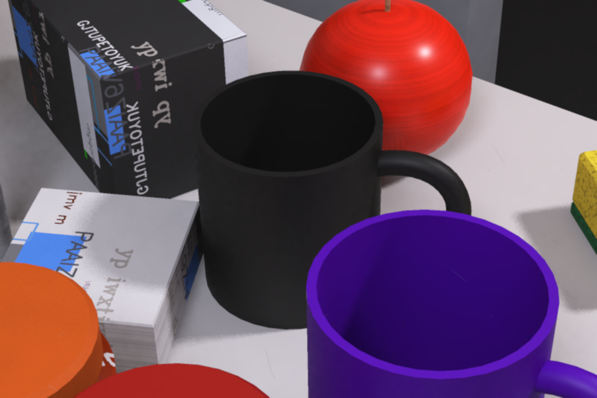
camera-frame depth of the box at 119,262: 46.1 cm
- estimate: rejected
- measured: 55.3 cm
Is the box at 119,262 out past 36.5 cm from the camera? Yes
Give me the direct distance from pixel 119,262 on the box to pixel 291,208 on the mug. 9.2 cm
